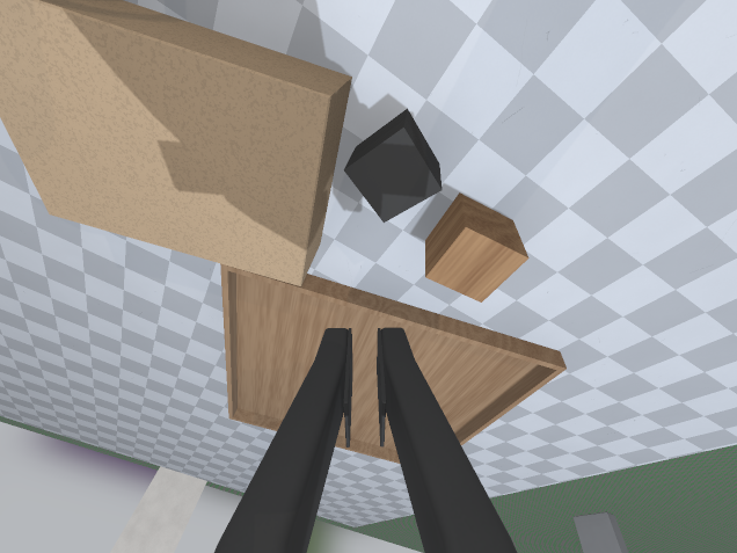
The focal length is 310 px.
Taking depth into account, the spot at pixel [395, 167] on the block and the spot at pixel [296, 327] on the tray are 0.199 meters apart.
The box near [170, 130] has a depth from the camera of 0.142 meters.
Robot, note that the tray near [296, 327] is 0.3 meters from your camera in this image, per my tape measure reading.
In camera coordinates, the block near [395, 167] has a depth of 0.152 meters.
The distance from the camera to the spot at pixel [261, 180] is 0.151 meters.
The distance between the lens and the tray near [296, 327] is 0.3 meters.
